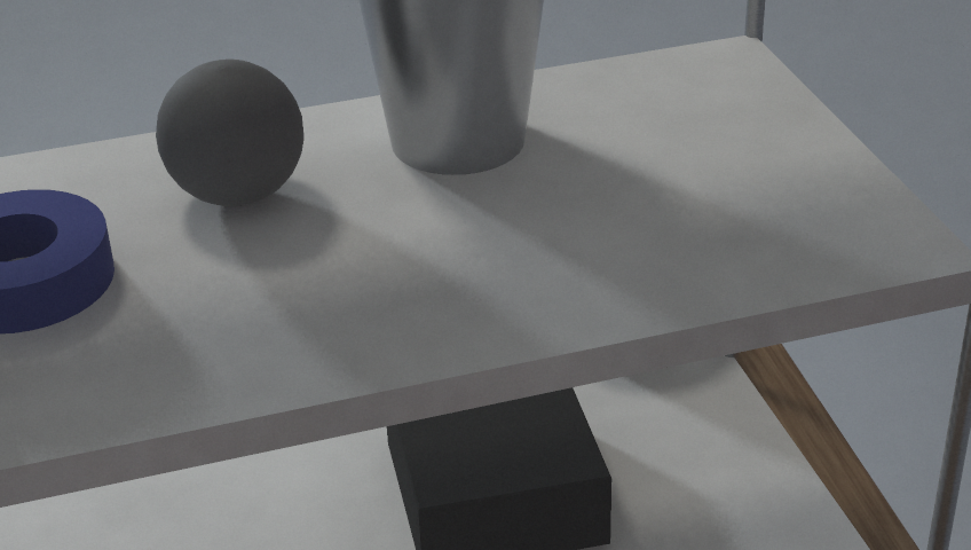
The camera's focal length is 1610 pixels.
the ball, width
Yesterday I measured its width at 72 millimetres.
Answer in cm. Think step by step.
Physical size = 7.2 cm (given)
No estimate is needed, so the answer is 7.2 cm.
